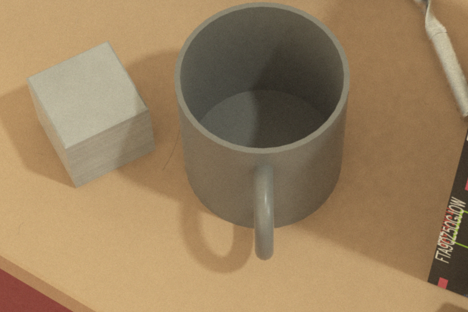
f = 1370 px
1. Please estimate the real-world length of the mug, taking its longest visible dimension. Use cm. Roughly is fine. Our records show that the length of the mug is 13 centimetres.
No need to estimate: it's 13 centimetres.
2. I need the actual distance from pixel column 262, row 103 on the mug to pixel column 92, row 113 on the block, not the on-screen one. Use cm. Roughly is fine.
I get 11 centimetres.
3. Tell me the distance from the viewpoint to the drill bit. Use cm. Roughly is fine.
The camera is 83 centimetres from the drill bit.
